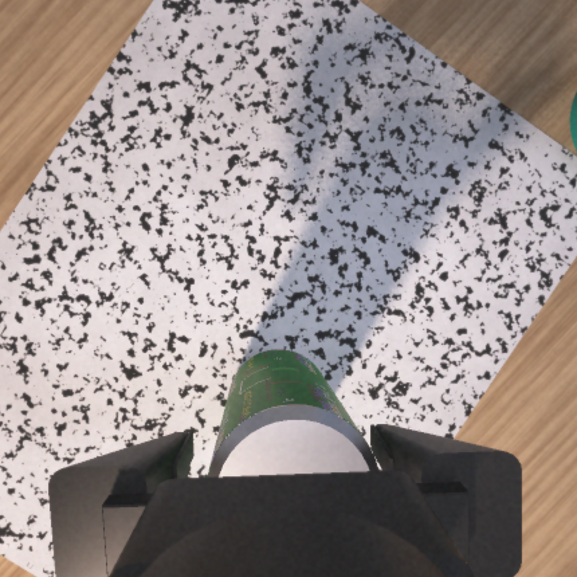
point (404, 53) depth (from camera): 26.3 centimeters
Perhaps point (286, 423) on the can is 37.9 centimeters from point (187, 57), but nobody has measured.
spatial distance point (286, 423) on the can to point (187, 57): 23.9 centimeters
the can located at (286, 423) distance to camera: 14 centimeters
